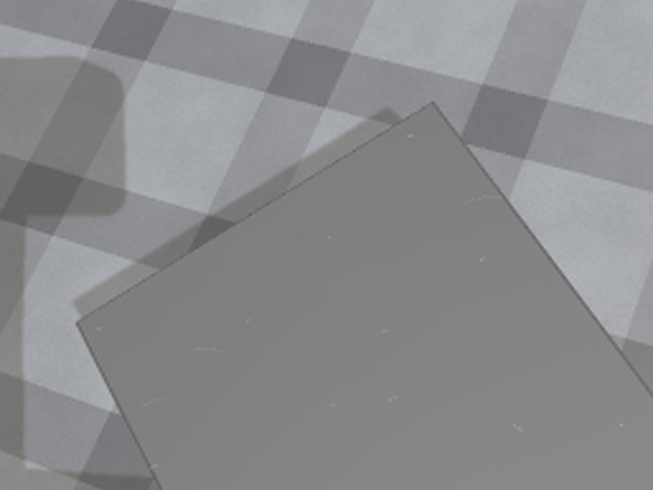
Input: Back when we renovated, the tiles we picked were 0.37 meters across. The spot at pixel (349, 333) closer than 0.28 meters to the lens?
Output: Yes
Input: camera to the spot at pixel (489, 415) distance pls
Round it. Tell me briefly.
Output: Close to 0.21 meters.
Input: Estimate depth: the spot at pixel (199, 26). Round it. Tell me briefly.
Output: About 0.3 meters from the camera.
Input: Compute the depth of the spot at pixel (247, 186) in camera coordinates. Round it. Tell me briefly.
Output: Approximately 0.28 meters.
